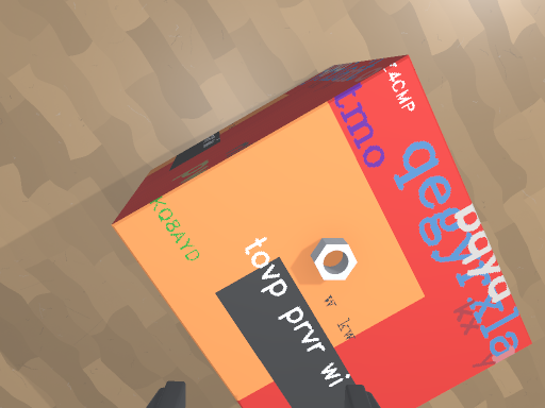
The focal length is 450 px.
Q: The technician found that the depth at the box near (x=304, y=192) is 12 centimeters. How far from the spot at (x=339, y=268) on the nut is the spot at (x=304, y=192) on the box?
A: 2.3 centimeters
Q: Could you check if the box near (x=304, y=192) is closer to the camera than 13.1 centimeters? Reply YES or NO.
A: YES
